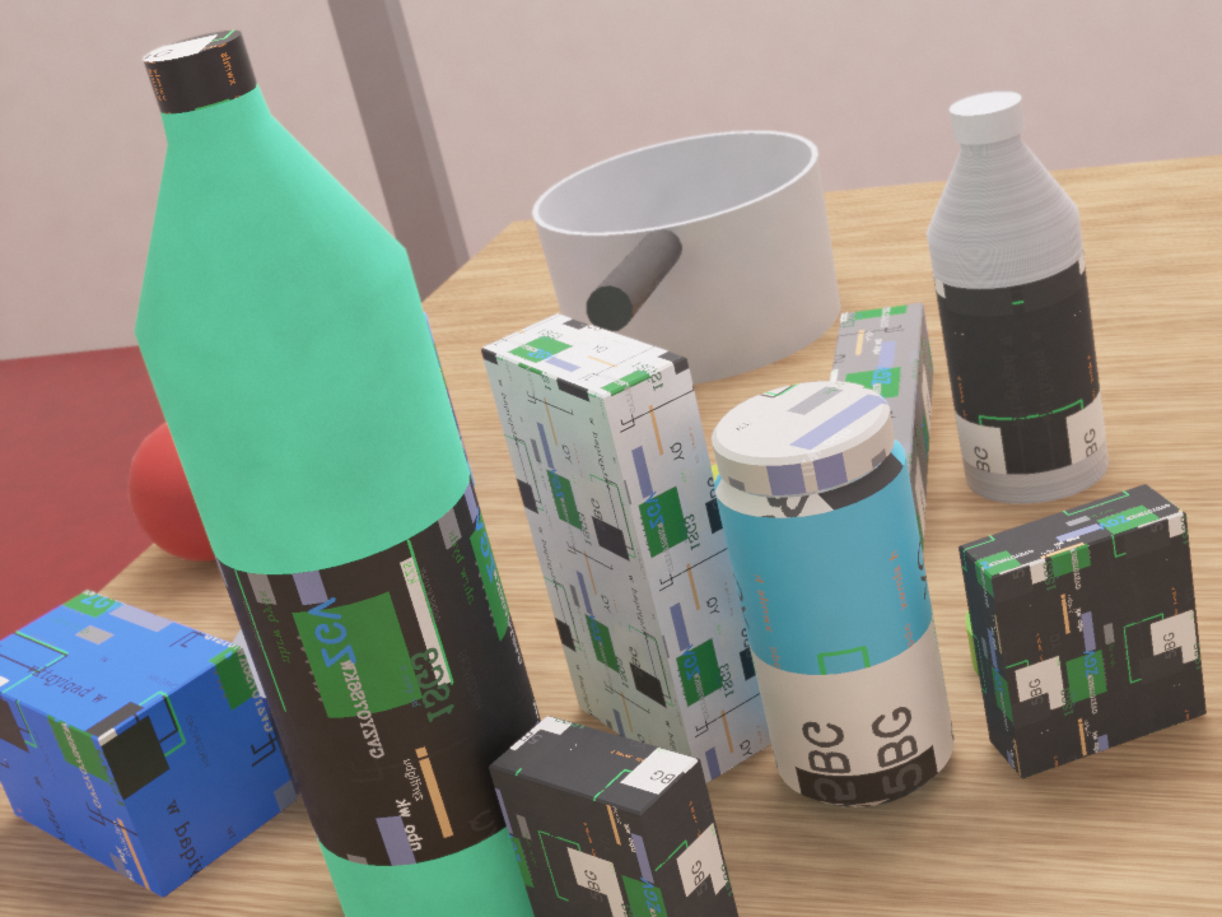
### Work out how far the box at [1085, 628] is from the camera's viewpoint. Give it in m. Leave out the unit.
0.621

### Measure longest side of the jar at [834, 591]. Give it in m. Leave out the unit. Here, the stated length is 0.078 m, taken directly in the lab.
0.078

